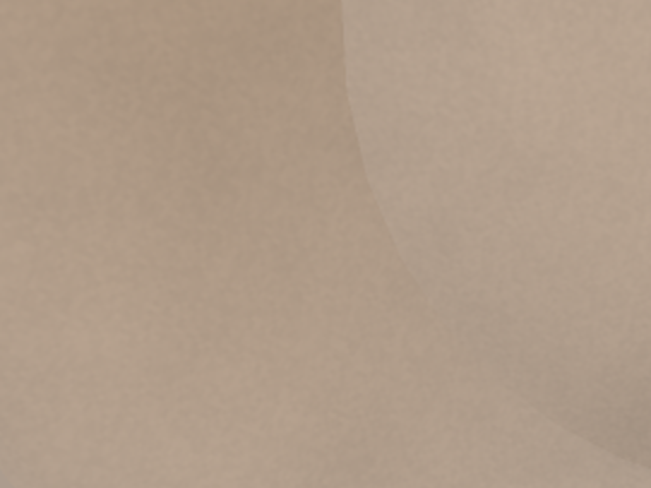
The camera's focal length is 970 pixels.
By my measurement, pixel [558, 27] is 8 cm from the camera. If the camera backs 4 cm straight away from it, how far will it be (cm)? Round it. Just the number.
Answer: 12
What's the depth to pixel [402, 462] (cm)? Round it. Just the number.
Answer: 10
